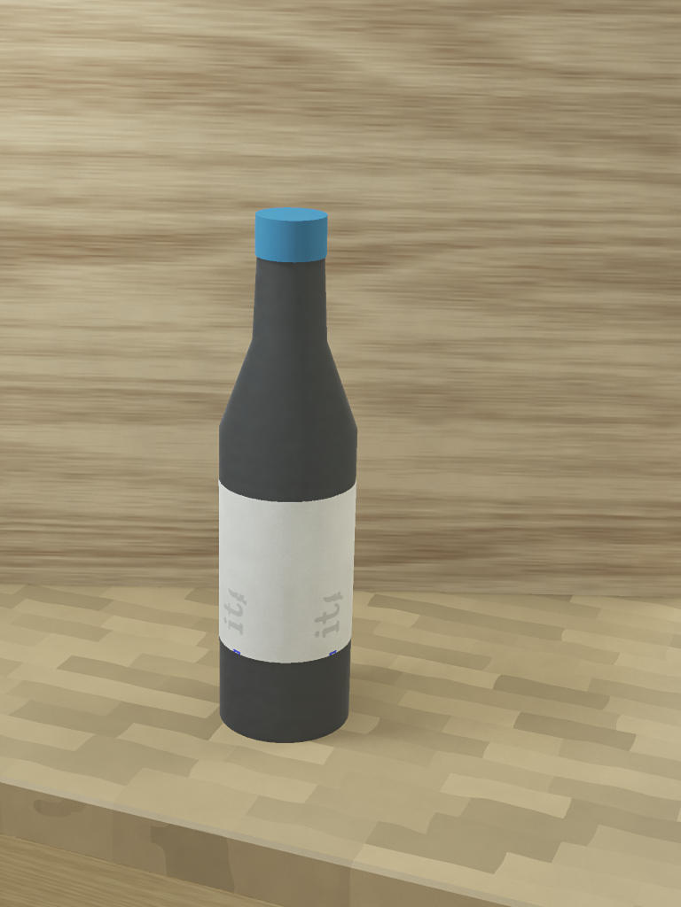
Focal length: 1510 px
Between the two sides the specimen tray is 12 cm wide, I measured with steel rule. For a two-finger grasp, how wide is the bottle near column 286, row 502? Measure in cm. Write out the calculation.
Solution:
Depth ≈ 65.0 cm
Opposite edges: (219, 475), (356, 475)
Size in pixels = 356 - 219 = 137 px
True size = depth · size in pixels / focal length = 65.0 · 137 / 1510 = 5.9 cm
